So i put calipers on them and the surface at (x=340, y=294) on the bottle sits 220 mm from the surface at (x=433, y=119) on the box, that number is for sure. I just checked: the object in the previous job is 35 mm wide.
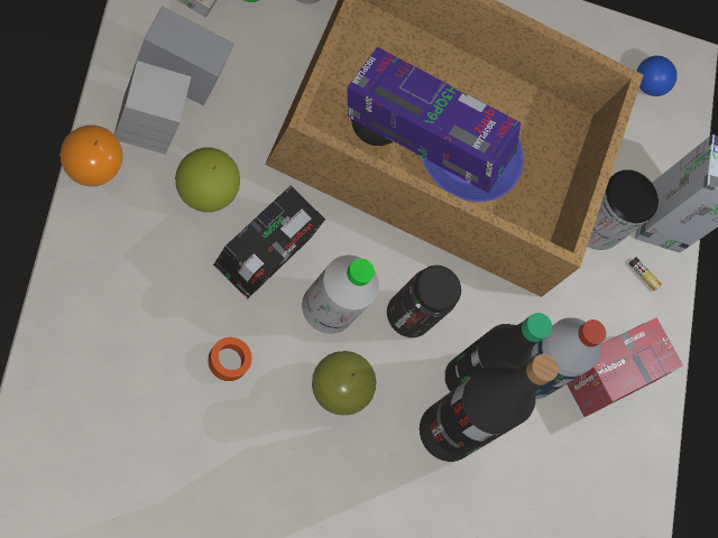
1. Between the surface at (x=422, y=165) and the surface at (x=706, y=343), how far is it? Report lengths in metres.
1.08
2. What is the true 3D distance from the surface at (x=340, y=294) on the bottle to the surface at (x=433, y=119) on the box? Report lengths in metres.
0.22
